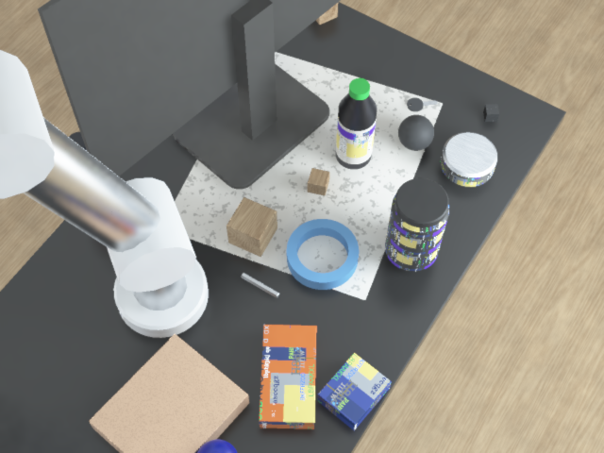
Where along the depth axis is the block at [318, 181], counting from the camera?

roughly 1.427 metres

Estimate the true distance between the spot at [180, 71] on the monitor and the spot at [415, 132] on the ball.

roughly 0.393 metres

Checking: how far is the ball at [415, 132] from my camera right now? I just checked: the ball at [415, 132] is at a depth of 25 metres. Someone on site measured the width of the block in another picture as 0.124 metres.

I think there's been a mix-up: it looks like 1.445 metres, not 25 metres.

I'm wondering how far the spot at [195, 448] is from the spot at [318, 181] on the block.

roughly 0.446 metres

